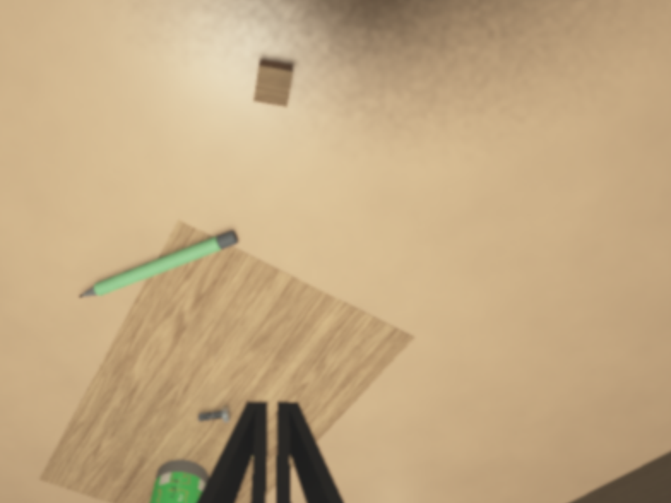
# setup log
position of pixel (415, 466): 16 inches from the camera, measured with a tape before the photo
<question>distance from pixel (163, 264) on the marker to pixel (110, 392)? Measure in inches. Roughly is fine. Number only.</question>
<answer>5</answer>
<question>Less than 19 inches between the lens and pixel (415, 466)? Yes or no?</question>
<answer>yes</answer>
